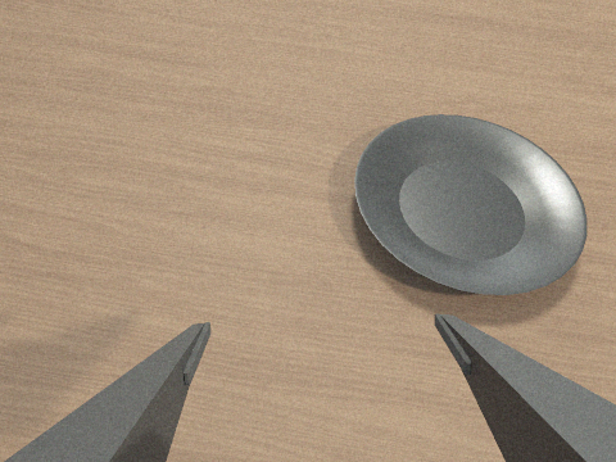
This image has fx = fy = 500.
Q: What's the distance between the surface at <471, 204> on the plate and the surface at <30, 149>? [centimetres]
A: 35.3 cm.
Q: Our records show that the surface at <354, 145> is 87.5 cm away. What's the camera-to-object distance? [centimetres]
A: 87.5 cm.
